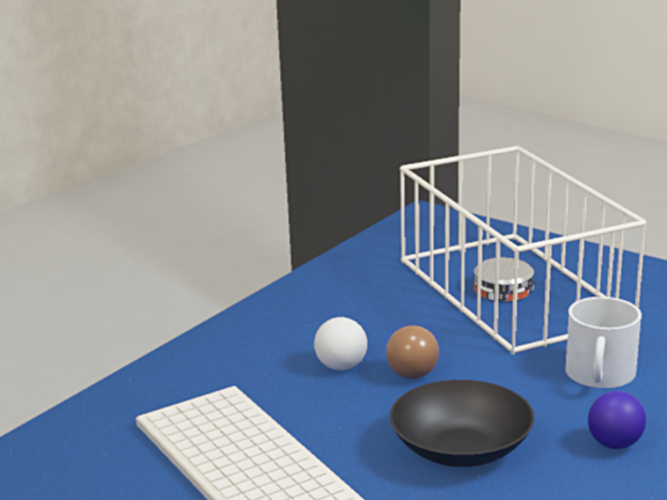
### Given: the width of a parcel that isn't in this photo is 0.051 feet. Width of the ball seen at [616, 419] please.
0.2 feet, roughly.

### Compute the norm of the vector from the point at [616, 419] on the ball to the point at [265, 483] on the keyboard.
Roughly 1.3 feet.

